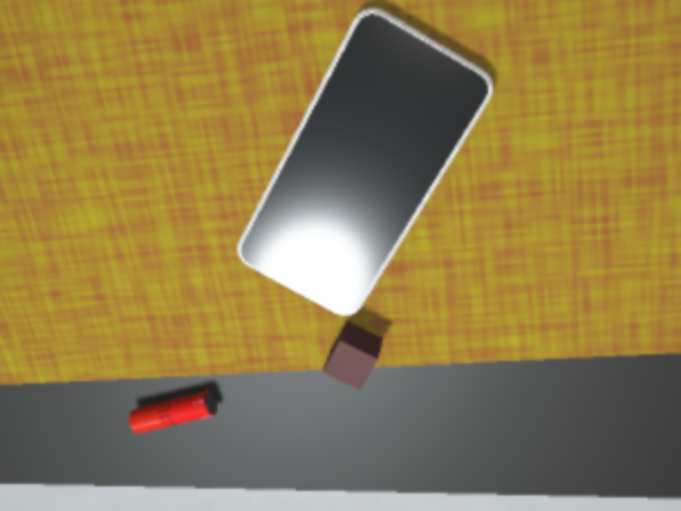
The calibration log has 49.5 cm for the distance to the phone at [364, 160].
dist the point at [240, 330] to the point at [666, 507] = 166.9 cm
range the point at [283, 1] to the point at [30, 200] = 21.2 cm
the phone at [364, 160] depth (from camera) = 49.5 cm
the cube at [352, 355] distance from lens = 53.1 cm
